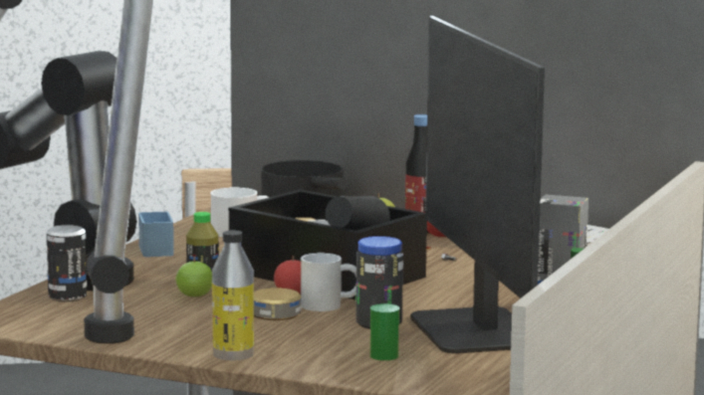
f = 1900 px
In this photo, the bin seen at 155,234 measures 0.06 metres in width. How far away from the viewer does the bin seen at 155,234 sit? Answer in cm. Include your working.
True size ~ 6.0 cm (from the question)
Edges: (138, 234), (172, 233)
Size in the image = sqrt((172 - 138)**2 + (234 - 233)**2) = 34 px
Depth = focal length * true size / size in the image = 1900 * 6.0 / 34 = 335.3 cm
